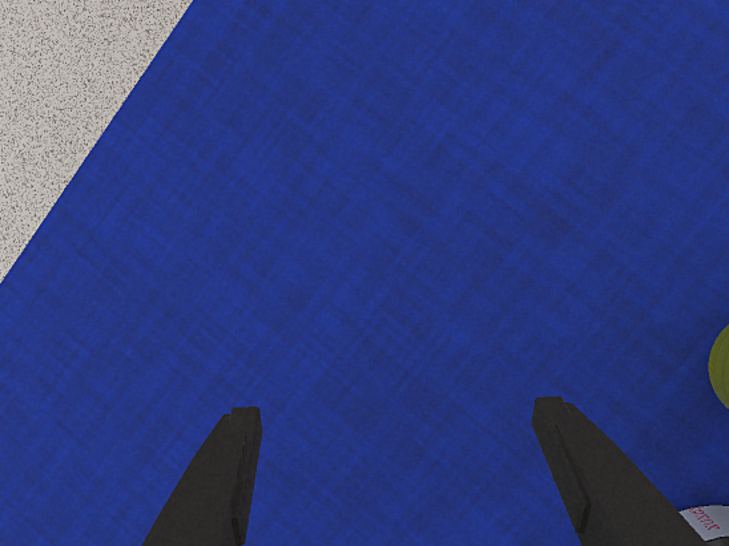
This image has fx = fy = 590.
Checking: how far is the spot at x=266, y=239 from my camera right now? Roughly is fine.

11 inches.

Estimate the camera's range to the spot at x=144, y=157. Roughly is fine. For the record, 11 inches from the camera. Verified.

11 inches.

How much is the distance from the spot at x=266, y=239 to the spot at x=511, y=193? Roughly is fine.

4 inches.

